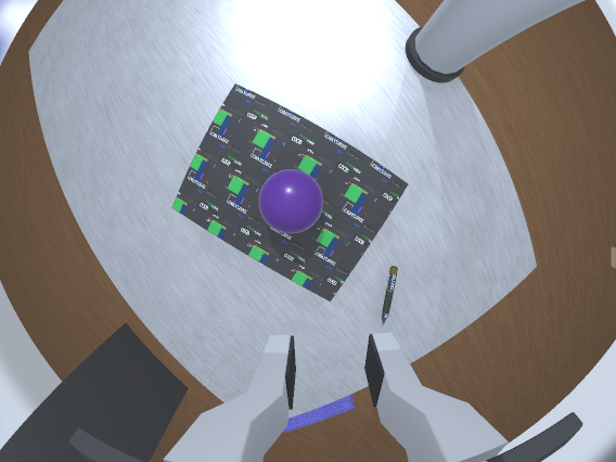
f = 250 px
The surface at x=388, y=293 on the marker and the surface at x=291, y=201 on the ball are 22.4 cm apart.
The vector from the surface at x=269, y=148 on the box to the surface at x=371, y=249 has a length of 19.2 cm.
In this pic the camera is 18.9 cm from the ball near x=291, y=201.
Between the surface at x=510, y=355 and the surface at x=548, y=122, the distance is 181.7 cm.
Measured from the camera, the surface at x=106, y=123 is 30.3 cm away.
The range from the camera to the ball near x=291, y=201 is 18.9 cm.
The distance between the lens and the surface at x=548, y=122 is 99.6 cm.
